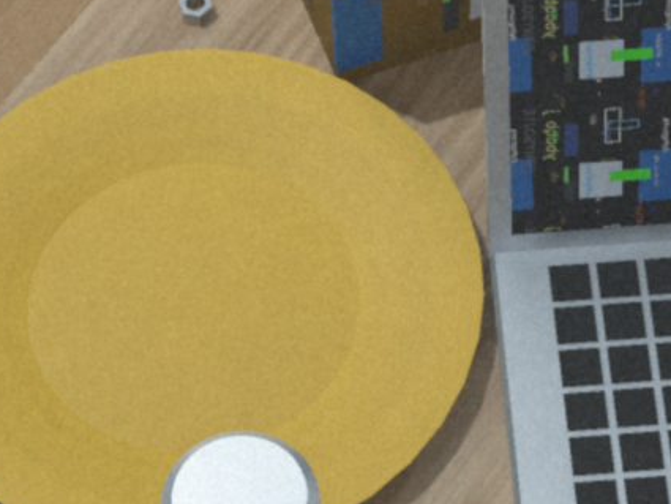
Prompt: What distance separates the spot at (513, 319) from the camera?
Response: 115.8 cm

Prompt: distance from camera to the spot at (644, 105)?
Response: 112.8 cm

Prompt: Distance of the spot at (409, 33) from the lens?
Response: 121.8 cm

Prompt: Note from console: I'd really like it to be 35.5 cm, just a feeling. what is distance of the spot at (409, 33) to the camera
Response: 121.8 cm

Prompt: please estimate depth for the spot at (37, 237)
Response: 119.2 cm

